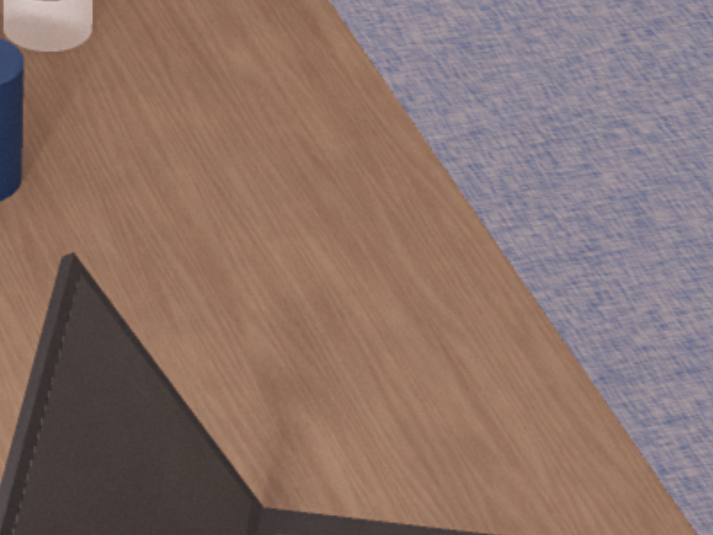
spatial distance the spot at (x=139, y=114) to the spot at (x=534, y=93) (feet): 5
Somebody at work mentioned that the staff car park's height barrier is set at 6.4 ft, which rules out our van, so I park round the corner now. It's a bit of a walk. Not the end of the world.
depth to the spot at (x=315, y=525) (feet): 5
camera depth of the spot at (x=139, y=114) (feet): 7
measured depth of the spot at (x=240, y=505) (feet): 5
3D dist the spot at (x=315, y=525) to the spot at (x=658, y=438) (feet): 4
